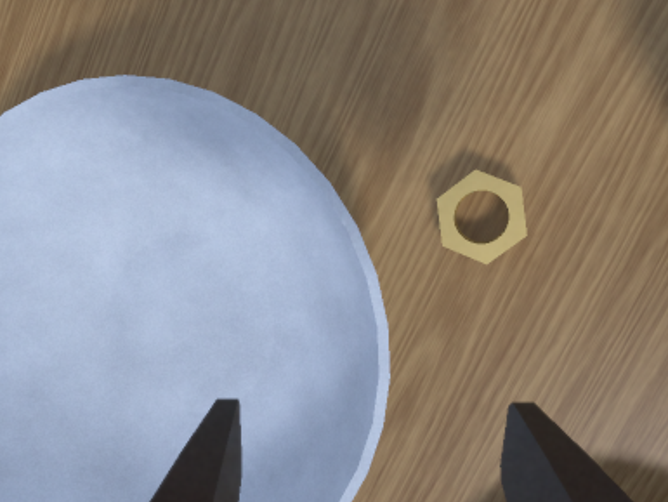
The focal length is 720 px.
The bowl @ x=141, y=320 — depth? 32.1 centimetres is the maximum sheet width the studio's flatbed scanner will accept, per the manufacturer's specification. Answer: 26.5 centimetres.
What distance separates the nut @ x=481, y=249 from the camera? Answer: 22.7 centimetres.
